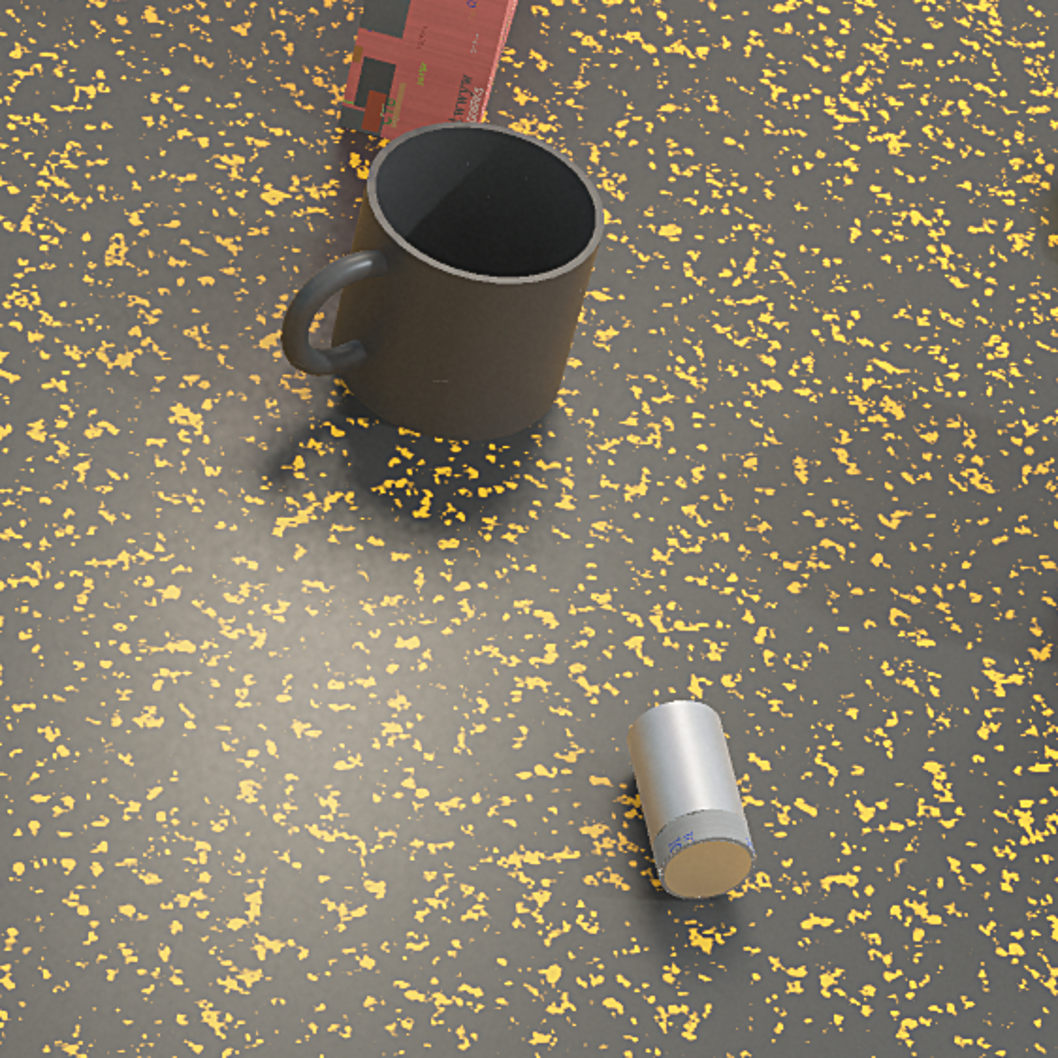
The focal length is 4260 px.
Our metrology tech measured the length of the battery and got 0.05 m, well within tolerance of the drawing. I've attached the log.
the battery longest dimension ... 0.05 m
